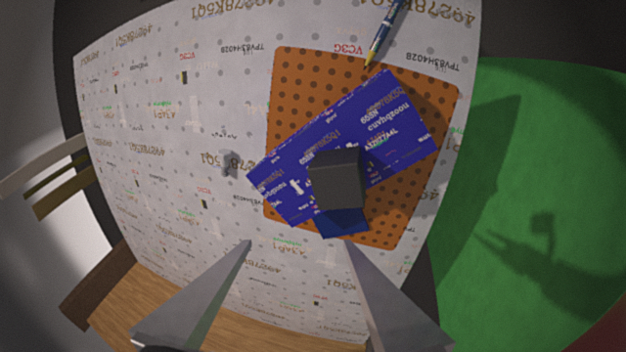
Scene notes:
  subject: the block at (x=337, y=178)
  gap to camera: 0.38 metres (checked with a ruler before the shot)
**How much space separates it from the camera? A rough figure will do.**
0.38 metres

